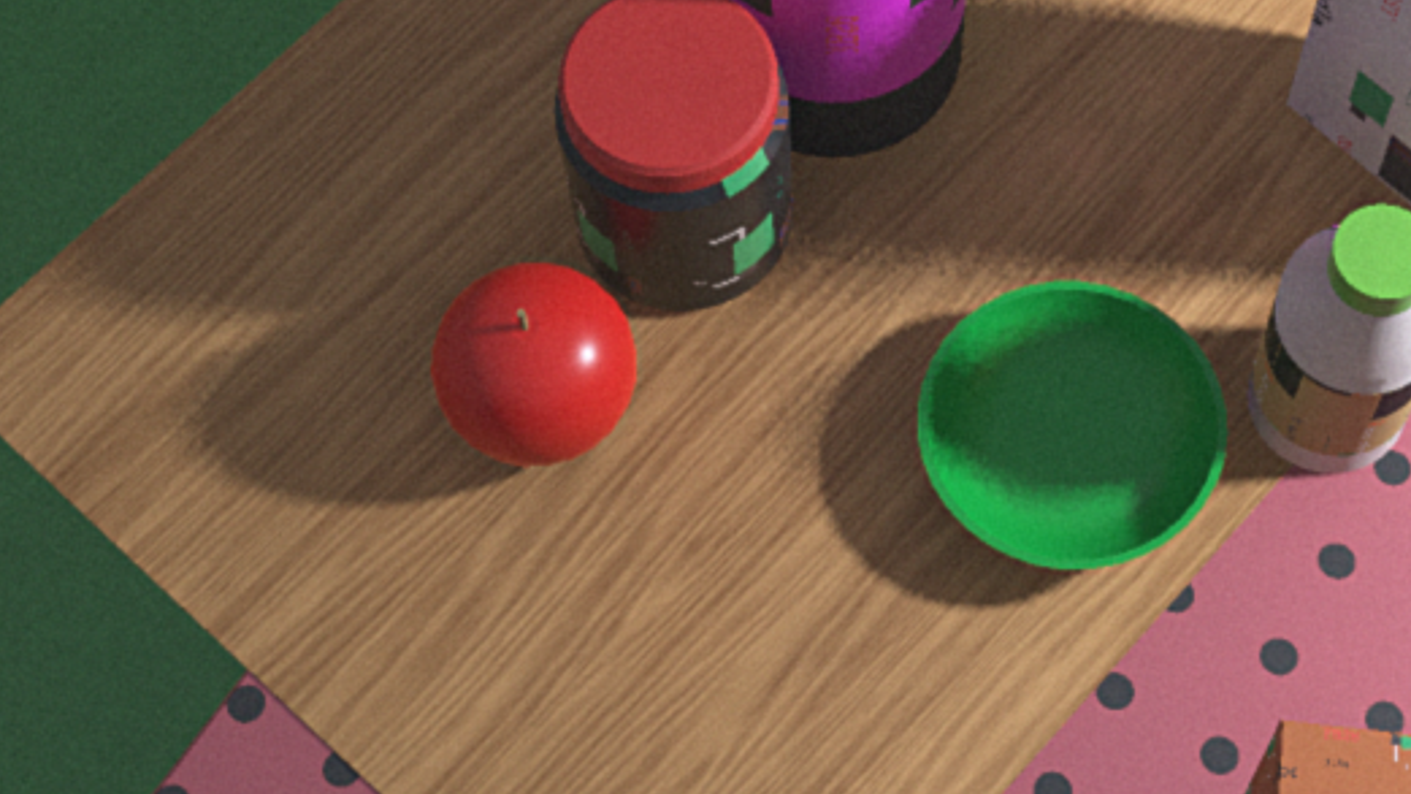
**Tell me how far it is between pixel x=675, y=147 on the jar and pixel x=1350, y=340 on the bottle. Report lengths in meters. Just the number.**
0.208

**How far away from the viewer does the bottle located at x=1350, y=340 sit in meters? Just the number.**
0.839

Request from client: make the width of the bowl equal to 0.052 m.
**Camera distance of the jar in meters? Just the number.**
0.853

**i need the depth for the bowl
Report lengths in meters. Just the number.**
0.919

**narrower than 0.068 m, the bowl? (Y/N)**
N

